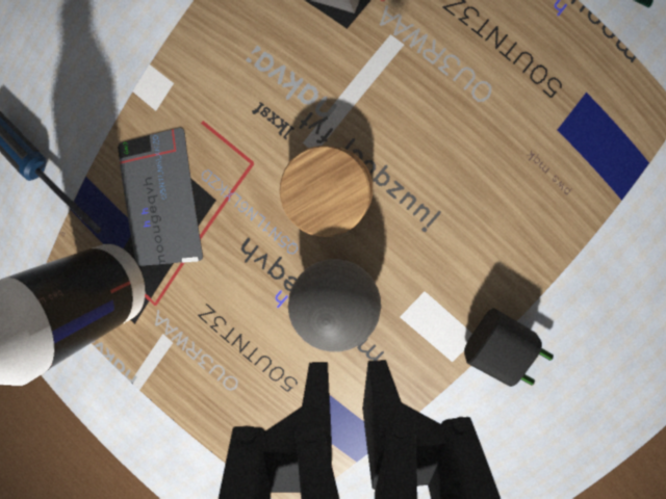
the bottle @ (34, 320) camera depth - 0.18 m.
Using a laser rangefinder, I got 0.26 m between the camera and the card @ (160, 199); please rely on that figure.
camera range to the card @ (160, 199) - 0.26 m.
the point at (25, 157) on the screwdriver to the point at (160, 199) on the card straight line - 0.12 m.
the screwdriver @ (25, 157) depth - 0.25 m.
